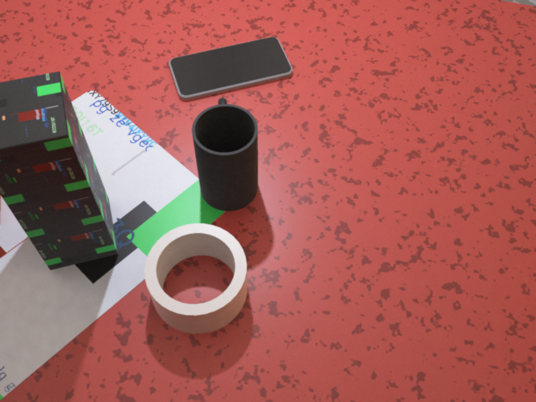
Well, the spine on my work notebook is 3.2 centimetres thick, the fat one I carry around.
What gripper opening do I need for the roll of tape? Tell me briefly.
9.5 centimetres, roughly.
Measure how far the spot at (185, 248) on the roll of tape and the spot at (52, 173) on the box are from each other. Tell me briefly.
Looks like 16.7 centimetres.
